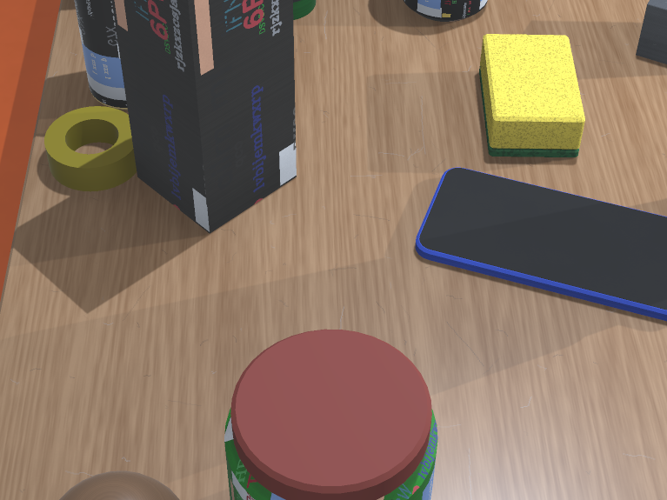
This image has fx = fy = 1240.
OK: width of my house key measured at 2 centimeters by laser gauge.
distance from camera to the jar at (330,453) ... 49 centimeters
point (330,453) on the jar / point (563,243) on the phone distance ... 26.6 centimeters
